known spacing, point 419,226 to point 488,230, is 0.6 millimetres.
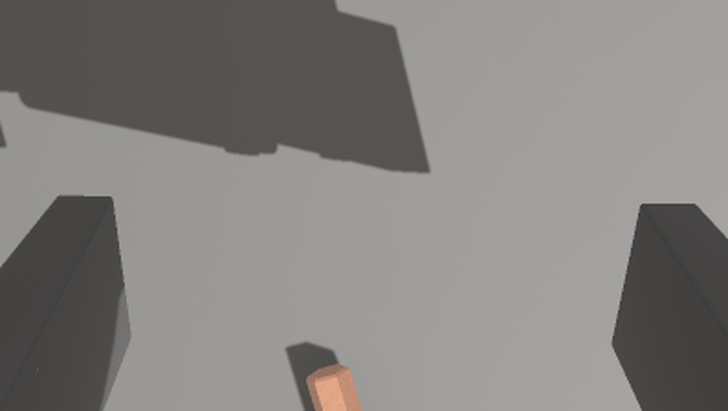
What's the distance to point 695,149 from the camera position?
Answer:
Depth: 139 millimetres.
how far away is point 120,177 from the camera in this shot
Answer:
Its depth is about 144 millimetres.
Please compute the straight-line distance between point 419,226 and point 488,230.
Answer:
0.6 millimetres can't be right. It looks like about 12 millimetres.
